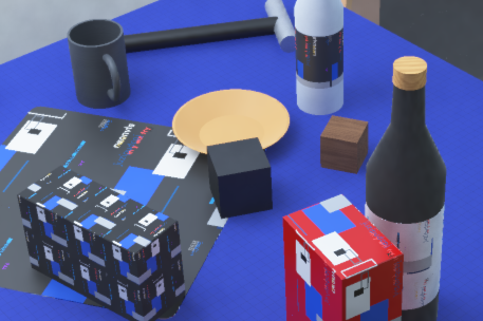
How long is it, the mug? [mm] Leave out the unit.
115
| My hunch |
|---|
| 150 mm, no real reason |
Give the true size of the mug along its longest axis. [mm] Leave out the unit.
115
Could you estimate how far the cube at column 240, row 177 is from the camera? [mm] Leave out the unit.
1384
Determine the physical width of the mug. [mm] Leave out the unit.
67
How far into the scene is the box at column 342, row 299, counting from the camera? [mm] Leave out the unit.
1096
